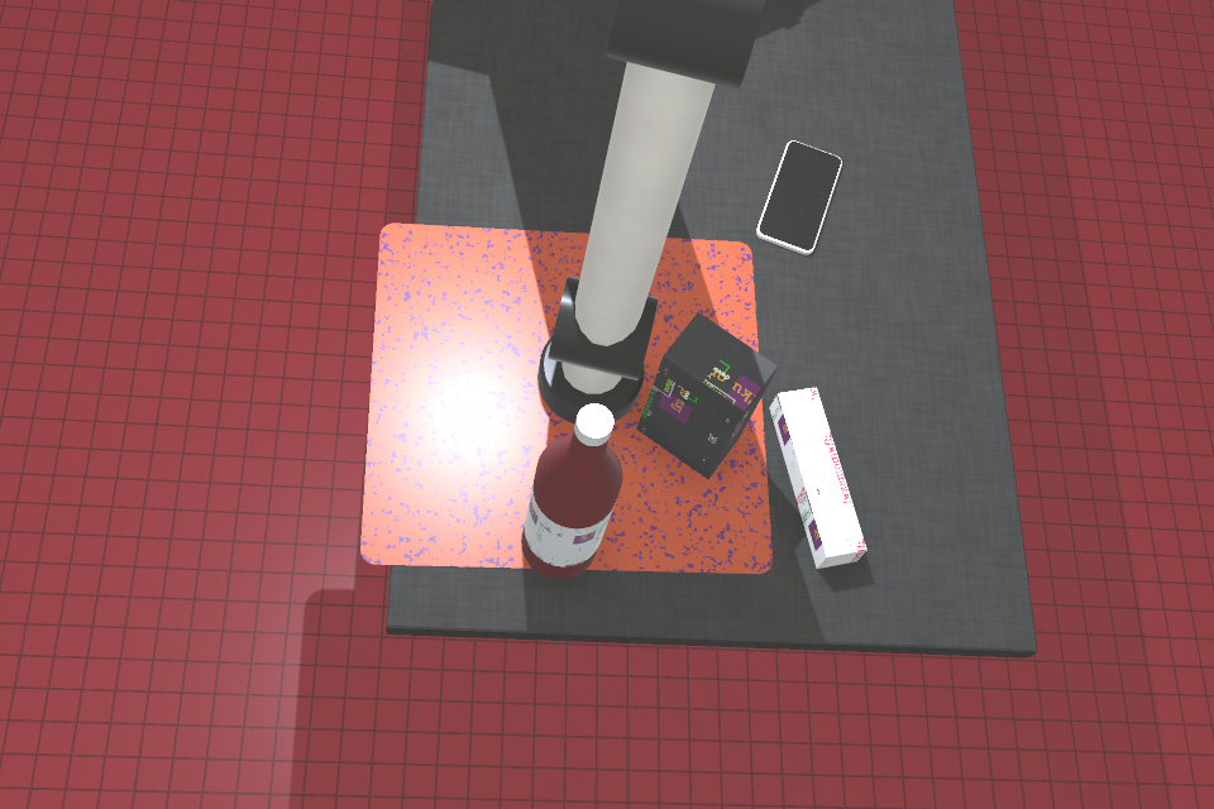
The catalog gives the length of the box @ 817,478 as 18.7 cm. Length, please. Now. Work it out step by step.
Physical size = 18.7 cm (as stated)
There's nothing to calculate: the length is 18.7 cm.
